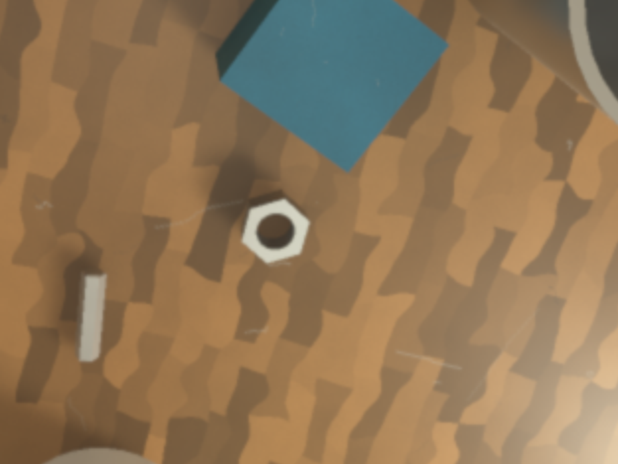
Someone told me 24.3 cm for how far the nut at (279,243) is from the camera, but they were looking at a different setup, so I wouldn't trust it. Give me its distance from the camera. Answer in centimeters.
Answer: About 28.1 cm
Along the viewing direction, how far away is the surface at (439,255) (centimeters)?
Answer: About 29.6 cm
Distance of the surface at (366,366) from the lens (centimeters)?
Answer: About 30.8 cm
